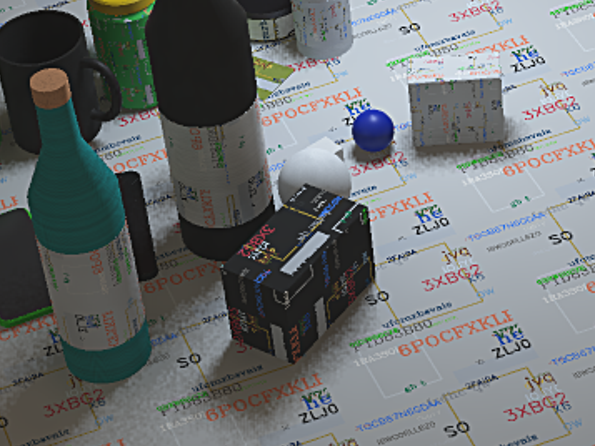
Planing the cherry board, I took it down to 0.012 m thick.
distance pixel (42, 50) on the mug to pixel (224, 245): 0.31 m.
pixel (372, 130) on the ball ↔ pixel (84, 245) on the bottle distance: 0.38 m.
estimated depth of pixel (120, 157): 2.23 m.
